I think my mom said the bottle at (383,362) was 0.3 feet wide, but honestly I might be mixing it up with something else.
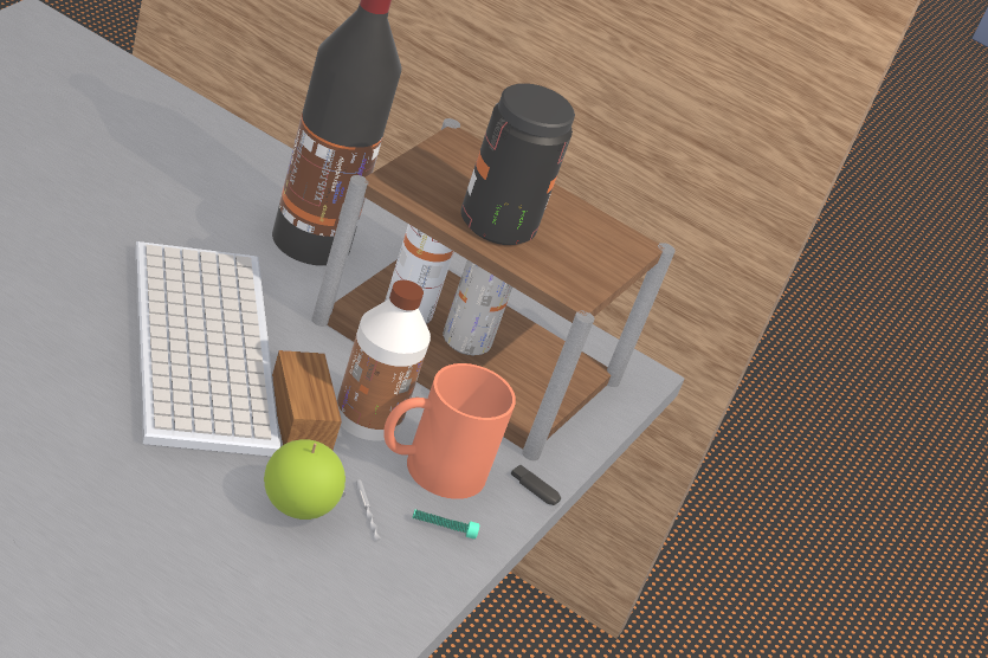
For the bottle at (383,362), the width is 0.2 feet.
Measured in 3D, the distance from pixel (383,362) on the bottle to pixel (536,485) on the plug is 0.7 feet.
